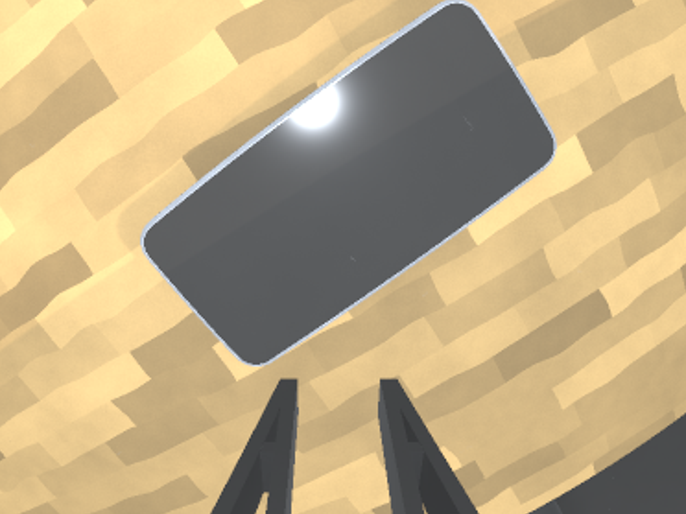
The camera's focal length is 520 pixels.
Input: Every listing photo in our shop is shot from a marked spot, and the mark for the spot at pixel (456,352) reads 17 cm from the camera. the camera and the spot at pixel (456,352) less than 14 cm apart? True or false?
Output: false
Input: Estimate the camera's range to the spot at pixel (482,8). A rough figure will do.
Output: 13 cm from the camera.
